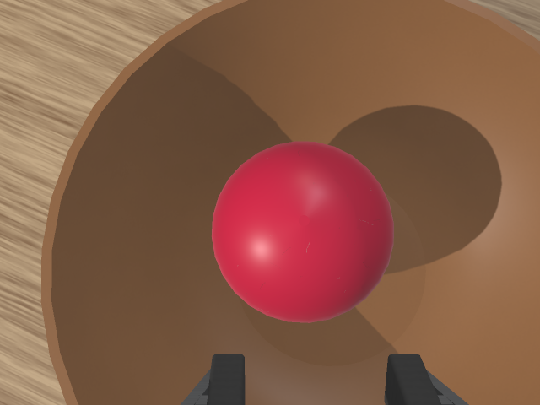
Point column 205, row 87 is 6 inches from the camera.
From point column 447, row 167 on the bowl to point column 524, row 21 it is 2 inches.
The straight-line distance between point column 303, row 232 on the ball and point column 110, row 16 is 4 inches.
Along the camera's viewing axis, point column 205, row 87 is 6 inches out.
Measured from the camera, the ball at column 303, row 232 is 5 inches away.
